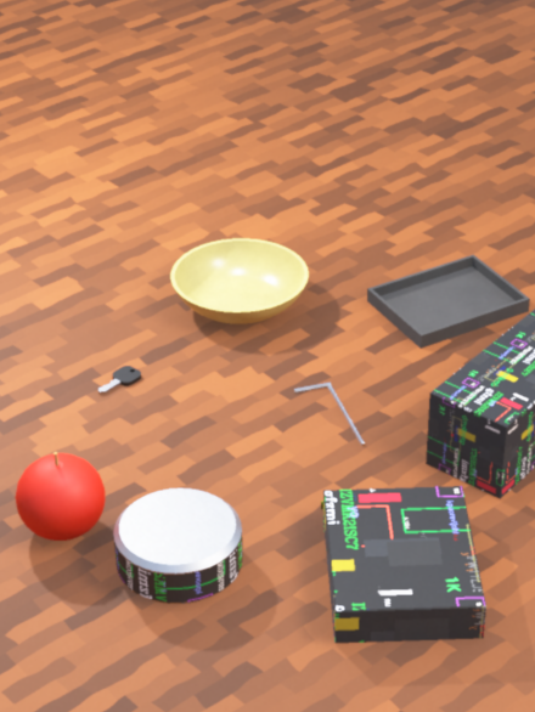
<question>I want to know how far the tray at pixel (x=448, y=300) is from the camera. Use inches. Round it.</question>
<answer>55 in or so.</answer>
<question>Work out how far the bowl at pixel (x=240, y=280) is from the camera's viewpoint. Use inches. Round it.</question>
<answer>It's 56 in away.</answer>
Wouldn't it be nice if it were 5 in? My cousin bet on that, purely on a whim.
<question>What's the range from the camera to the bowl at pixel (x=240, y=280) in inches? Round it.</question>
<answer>I'd estimate 56 in.</answer>
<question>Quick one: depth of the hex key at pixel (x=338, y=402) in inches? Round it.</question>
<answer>50 in, roughly.</answer>
